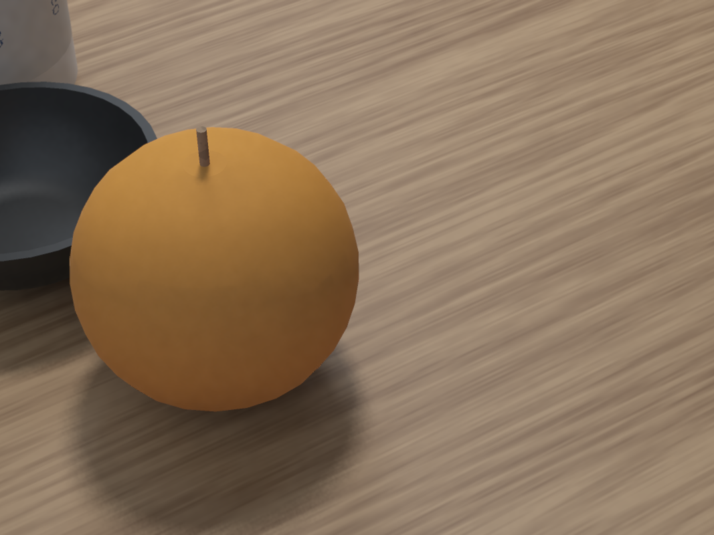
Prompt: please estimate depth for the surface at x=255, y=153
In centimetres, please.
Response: ~36.3 cm

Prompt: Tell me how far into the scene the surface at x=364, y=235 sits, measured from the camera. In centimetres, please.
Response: ~44.2 cm

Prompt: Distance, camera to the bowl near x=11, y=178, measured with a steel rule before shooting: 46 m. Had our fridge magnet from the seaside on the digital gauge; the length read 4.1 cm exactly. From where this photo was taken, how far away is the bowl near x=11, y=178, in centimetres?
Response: 46 m can't be right. It looks like about 45.5 cm.

